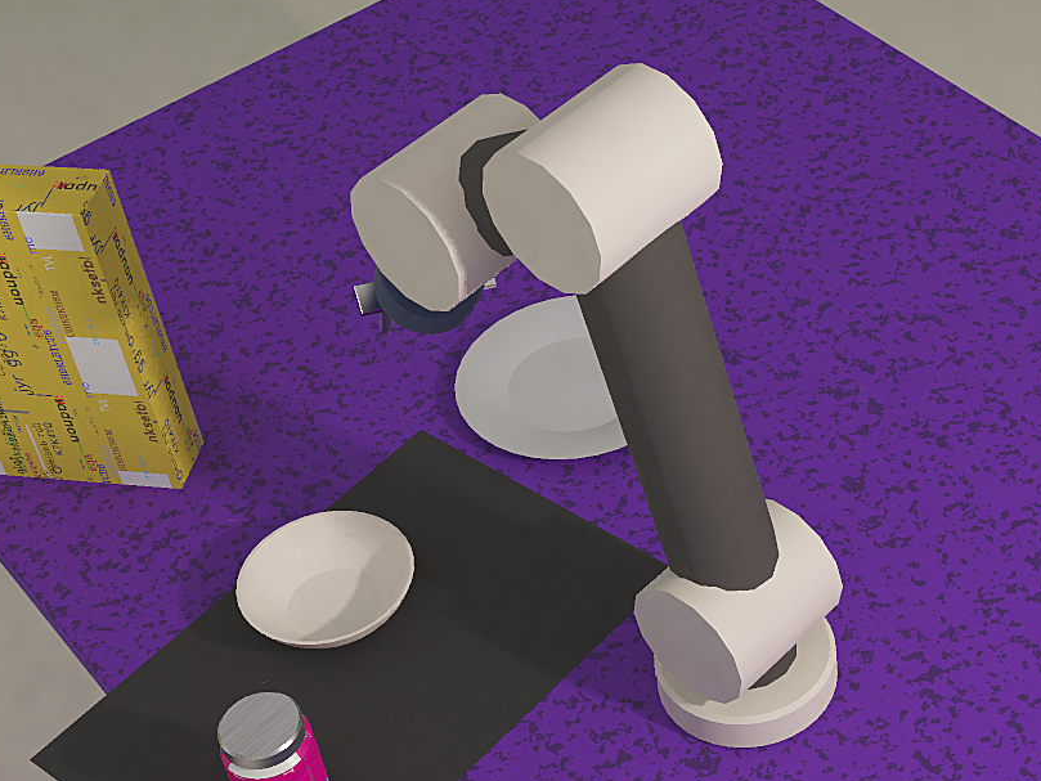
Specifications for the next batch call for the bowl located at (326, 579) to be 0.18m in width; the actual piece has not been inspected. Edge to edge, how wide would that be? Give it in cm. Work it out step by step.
Depth ≈ 175.0 cm
Edge pixels: (238, 579), (411, 579)
Size in the image = 411 − 238 = 173 px
Focal length ≈ 2240 px
Physical size = depth × size in the image ÷ focal length = 175.0 × 173 ÷ 2240 = 13.5 cm
